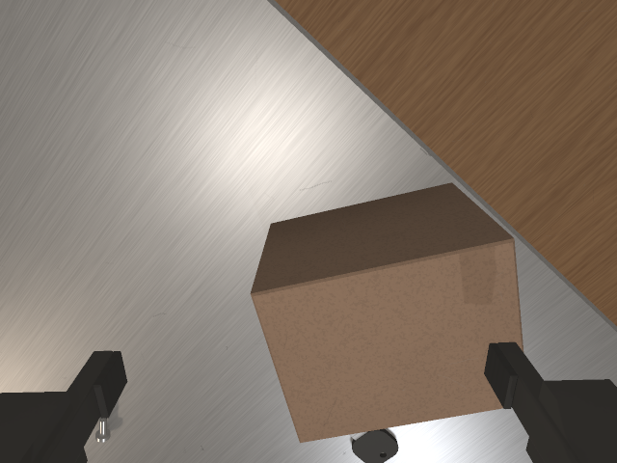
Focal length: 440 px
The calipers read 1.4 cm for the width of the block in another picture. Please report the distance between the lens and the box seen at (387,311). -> 13.9 cm
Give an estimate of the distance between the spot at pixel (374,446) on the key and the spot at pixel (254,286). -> 15.3 cm
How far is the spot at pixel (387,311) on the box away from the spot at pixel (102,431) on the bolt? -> 19.1 cm
